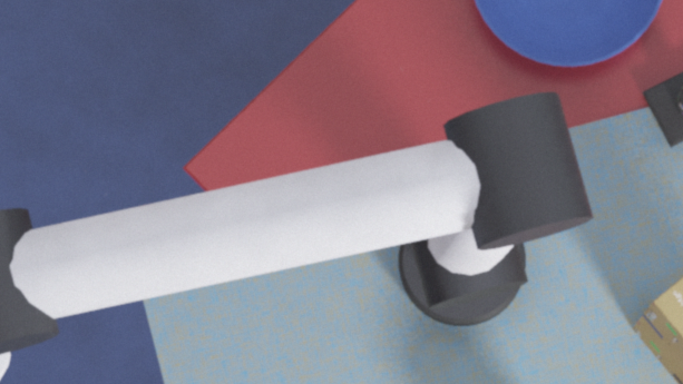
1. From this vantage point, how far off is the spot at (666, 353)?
2.71m
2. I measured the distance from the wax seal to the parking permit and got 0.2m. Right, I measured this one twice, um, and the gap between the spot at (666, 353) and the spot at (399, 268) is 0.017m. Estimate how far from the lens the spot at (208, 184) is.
2.84m
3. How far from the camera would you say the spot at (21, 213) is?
2.29m
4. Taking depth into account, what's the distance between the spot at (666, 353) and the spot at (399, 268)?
I think there's been a mix-up: it looks like 0.25m, not 0.017m.
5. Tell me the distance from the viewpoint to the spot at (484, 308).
2.78m
